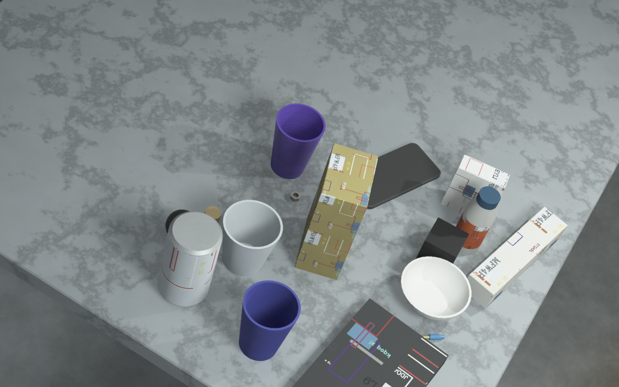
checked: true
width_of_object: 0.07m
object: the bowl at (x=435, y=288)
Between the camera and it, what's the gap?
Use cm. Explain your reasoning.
Physical span = 7.0 cm (your figure)
Edges: (401, 288), (470, 288)
Span in pixels = 470 - 401 = 69 px
Focal length ~ 1210 px
Distance from the camera = focal length * physical span / span in pixels = 1210 * 7.0 / 69 = 122.8 cm
